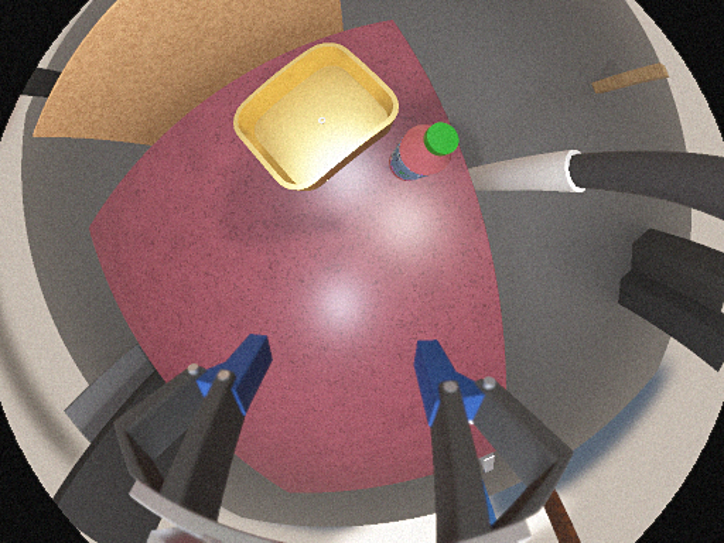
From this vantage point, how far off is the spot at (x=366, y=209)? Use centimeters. 36.2
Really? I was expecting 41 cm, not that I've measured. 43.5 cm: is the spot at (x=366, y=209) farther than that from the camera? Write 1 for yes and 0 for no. 0
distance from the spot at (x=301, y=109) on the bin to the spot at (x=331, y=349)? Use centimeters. 42.7
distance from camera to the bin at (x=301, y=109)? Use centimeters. 30.9
